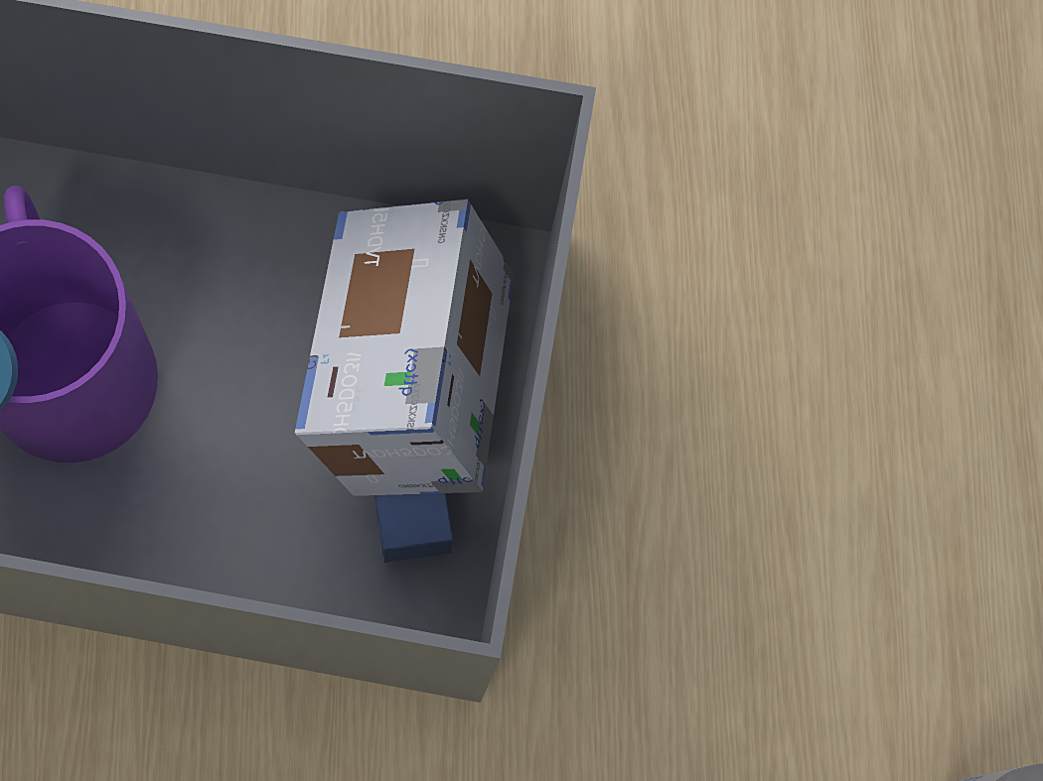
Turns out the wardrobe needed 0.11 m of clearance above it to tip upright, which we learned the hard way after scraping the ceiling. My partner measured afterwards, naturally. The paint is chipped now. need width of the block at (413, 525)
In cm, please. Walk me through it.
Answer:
Distance from the camera ≈ 86.2 cm
Endpoints: (380, 529), (449, 519)
Size in pixels = √((449 − 380)² + (529 − 519)²) = 70 px
Focal length ≈ 1750 px
Real size = distance from the camera × size in pixels ÷ focal length = 86.2 × 70 ÷ 1750 = 3.4 cm
